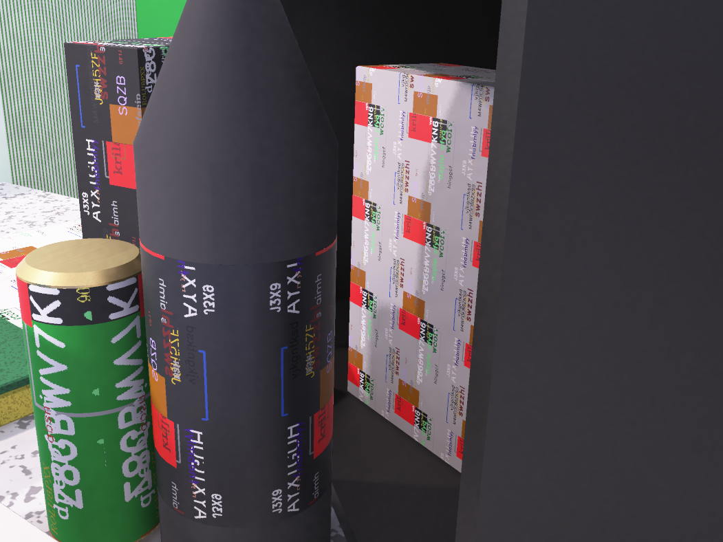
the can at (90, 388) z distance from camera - 31.4 cm.
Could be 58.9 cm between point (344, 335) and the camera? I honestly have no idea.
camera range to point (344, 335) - 54.5 cm.
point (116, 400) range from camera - 32.1 cm.
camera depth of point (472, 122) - 34 cm.
